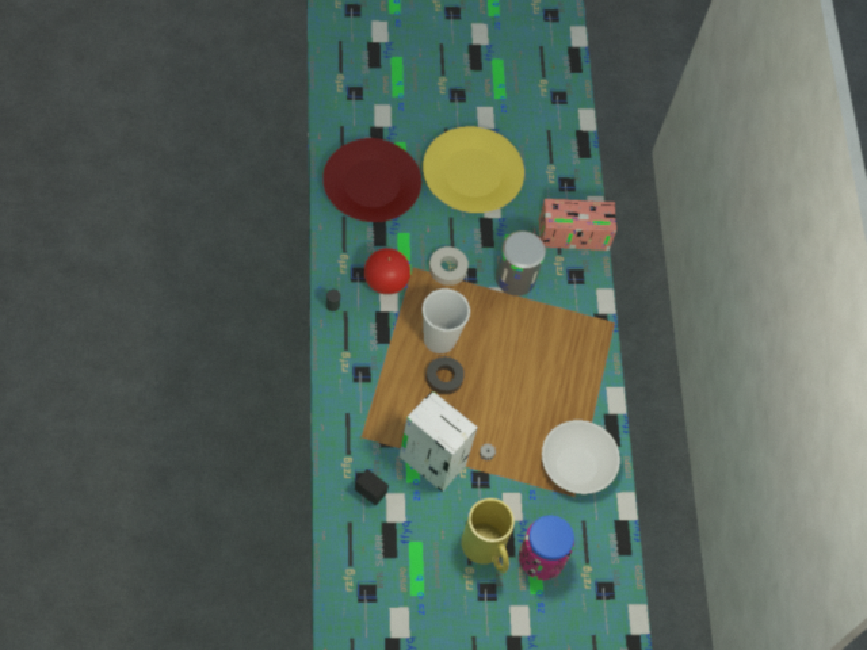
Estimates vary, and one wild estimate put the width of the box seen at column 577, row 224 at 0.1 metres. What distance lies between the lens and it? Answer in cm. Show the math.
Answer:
Physical size ≈ 8.7 cm
Endpoints: (576, 248), (578, 201)
Size in the image = sqrt((578 - 576)^2 + (248 - 201)^2) = 47 px
Focal length ≈ 1600 px
Distance from the camera = focal length * physical size / size in the image = 1600 * 8.7 / 47 = 296.2 cm
